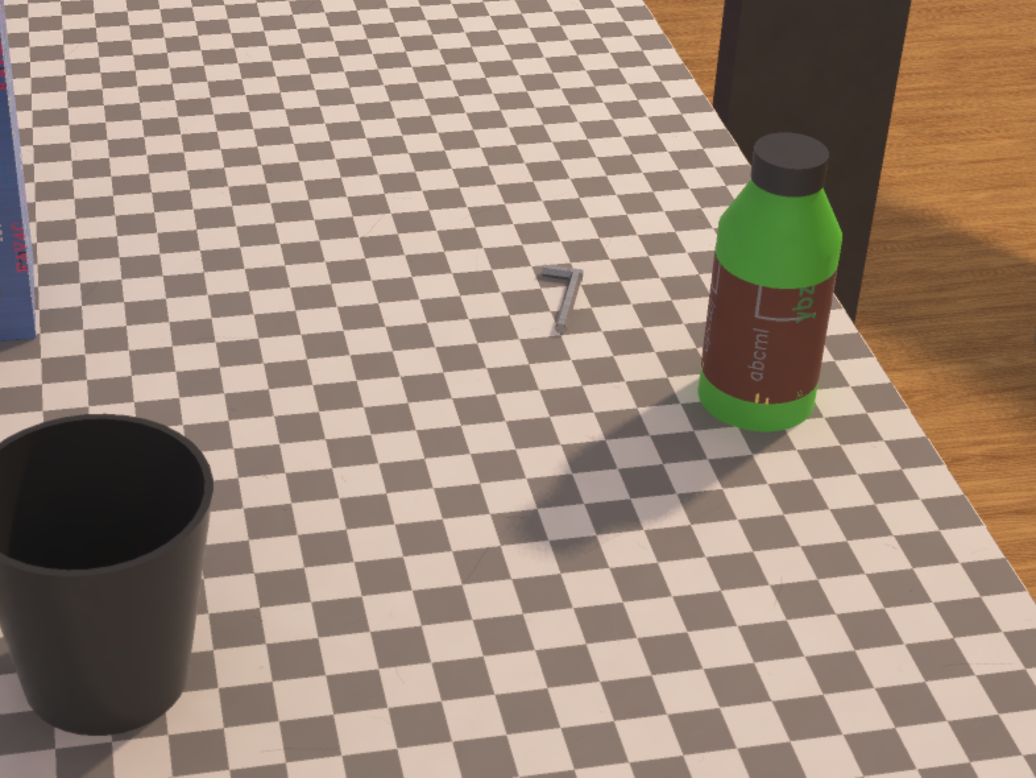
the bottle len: 5.1 inches
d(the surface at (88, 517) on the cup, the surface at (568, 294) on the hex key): 11.4 inches
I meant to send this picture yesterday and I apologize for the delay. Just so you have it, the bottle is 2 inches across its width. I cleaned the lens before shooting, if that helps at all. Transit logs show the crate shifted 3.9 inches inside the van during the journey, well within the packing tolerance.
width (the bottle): 2 inches
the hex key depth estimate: 35.8 inches
